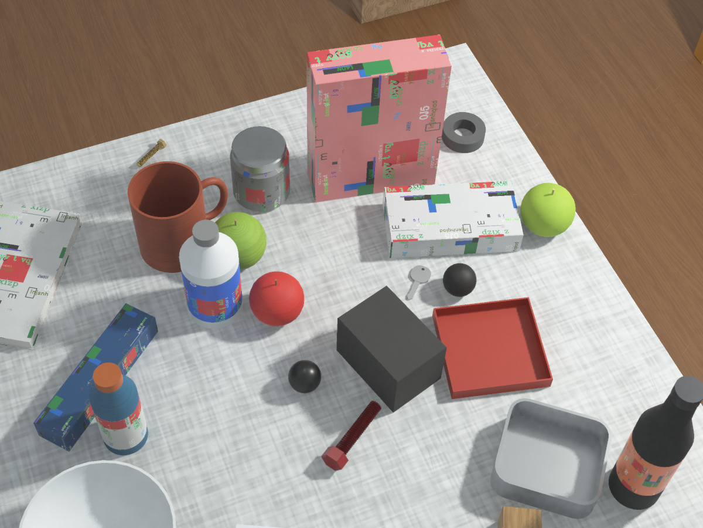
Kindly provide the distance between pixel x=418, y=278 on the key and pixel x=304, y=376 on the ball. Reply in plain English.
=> approx 0.22 m
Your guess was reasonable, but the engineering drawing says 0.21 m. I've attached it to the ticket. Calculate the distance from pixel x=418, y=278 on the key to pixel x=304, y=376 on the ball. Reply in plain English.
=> Straight line: 0.21 m.
